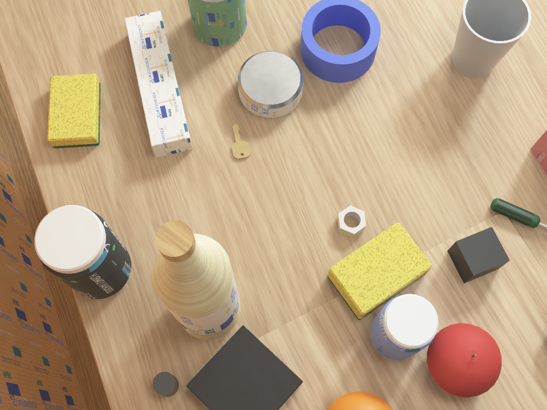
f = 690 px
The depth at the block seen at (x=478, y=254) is 804 millimeters.
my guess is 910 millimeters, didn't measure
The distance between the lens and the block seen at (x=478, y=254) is 804 millimeters.
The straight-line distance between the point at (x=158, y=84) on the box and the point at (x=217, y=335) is 327 millimeters.
